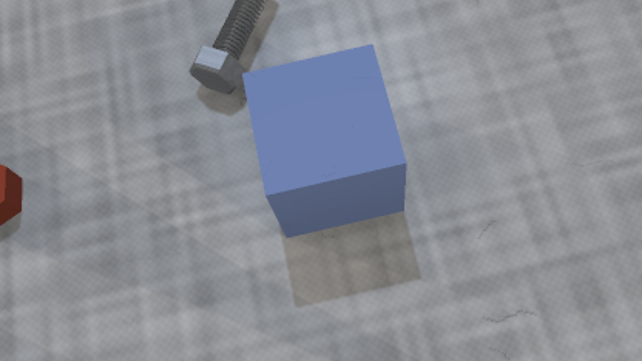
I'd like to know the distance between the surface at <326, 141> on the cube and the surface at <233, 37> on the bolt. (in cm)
5.3cm
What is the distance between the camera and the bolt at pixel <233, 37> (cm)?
17.6cm
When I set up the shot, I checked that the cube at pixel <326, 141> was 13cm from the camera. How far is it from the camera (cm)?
13cm
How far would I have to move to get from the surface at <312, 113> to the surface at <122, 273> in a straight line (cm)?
6cm
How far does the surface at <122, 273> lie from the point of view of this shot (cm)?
15.3cm
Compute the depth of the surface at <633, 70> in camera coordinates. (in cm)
16cm
